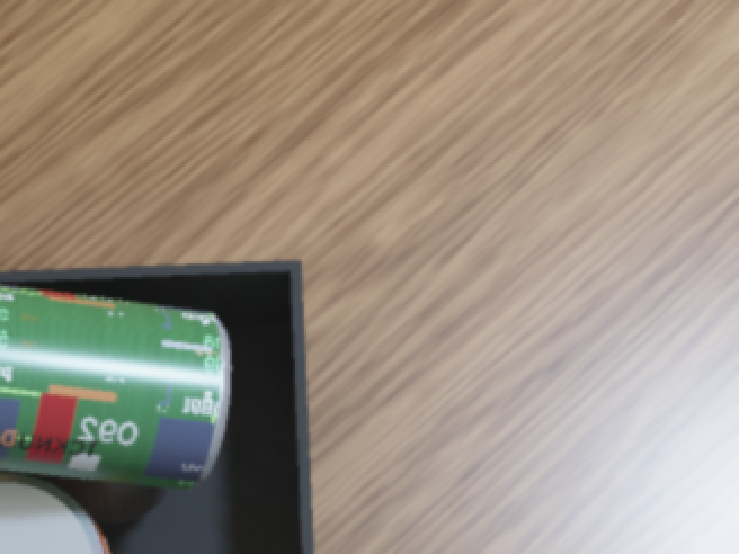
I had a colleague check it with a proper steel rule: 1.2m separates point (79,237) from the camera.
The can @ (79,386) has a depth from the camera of 1.04m.
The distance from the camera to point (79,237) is 1.2m.
